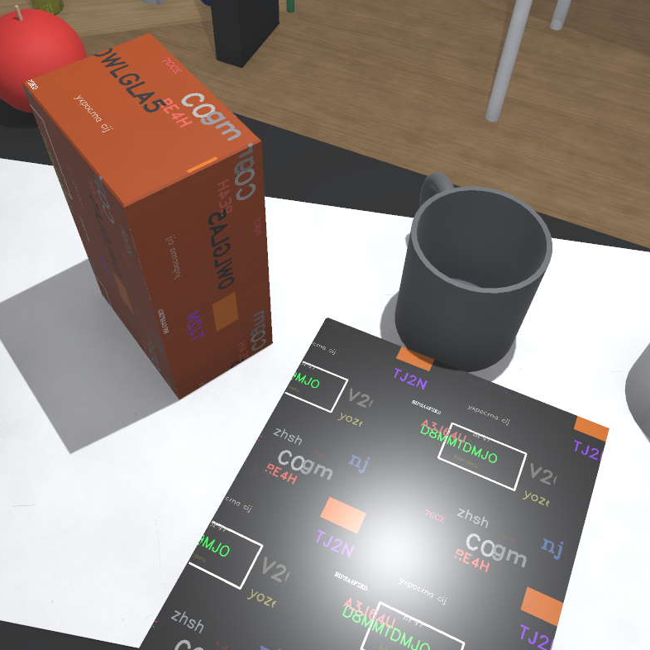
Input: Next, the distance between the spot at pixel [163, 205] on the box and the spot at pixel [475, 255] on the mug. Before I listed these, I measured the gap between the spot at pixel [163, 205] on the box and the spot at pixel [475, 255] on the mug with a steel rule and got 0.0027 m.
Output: Roughly 0.22 m. The 0.0027 m figure must have the wrong number or unit.
